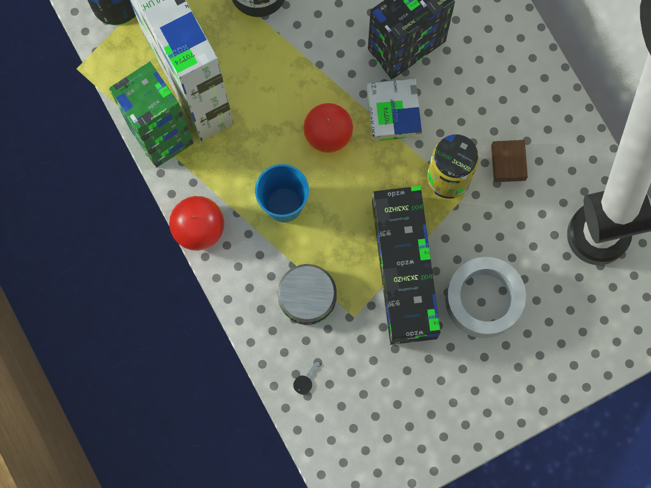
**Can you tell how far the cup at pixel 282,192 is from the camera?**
Approximately 2.1 meters.

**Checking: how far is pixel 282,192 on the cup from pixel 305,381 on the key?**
Approximately 0.28 meters.

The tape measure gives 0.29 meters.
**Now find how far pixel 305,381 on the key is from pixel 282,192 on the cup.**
0.29 meters.

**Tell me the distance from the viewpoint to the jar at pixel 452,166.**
Approximately 2.03 meters.

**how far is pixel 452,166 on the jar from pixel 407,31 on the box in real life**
Approximately 0.2 meters.

